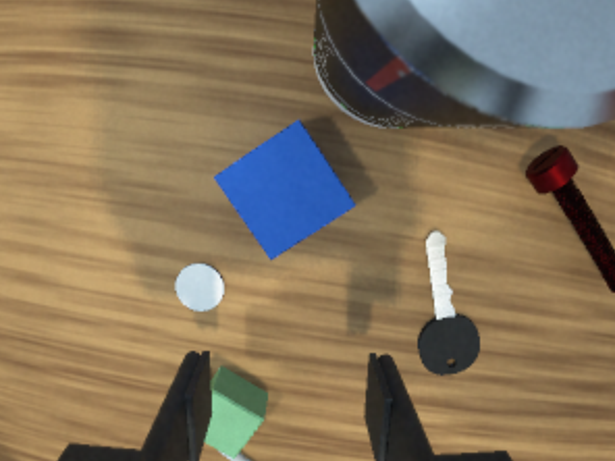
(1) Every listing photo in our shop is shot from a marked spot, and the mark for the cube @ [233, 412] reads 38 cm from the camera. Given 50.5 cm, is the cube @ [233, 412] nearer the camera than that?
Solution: Yes.
